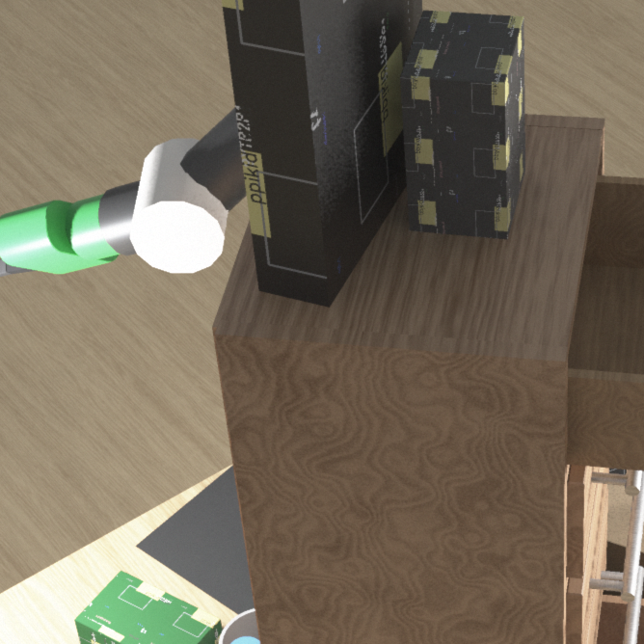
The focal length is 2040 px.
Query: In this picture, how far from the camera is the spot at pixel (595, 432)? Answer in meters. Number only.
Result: 1.38
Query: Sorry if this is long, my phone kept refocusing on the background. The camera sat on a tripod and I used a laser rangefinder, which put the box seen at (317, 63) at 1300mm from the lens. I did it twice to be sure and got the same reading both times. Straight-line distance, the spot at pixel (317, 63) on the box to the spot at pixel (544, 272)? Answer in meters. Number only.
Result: 0.24
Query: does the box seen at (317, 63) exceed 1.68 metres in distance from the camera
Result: No.
